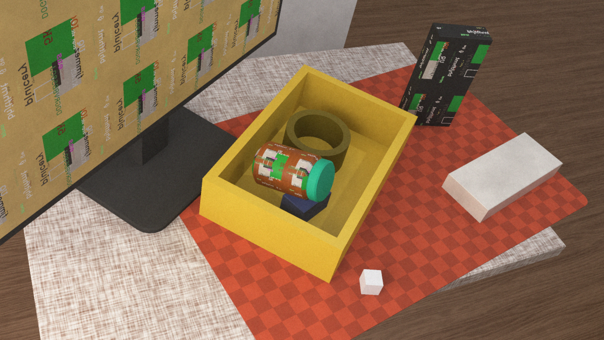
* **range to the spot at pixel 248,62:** 41.8 inches
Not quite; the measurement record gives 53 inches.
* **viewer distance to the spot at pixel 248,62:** 53 inches
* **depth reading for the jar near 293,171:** 39.2 inches
